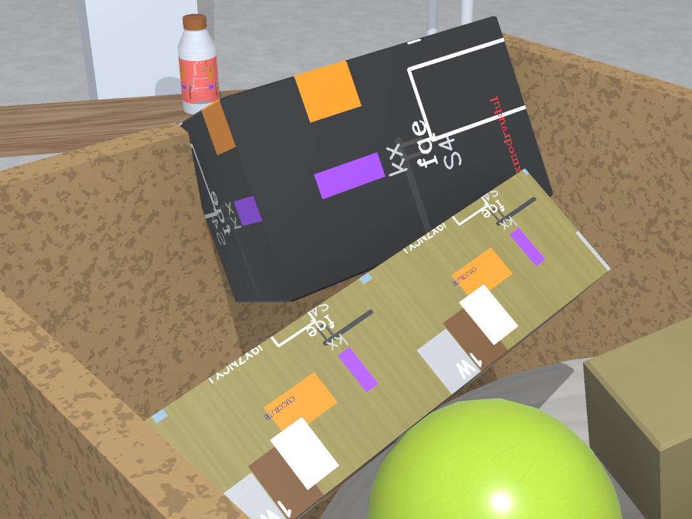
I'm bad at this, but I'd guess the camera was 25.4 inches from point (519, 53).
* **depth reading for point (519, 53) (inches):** 18.7
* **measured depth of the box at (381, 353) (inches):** 13
